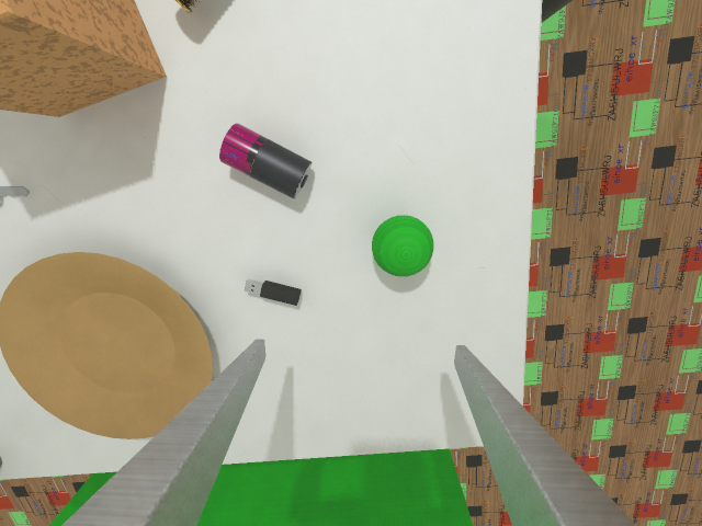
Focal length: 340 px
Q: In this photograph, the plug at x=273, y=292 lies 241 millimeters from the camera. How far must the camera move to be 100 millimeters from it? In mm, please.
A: 141
